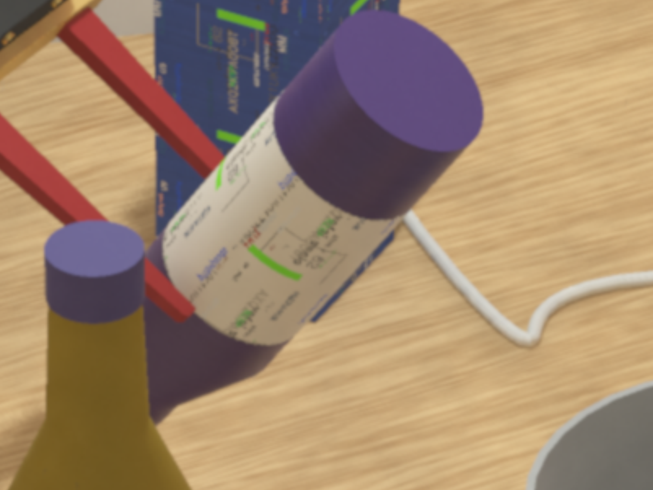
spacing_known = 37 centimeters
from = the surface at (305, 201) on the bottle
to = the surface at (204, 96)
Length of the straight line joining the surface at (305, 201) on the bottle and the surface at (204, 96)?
37 centimeters
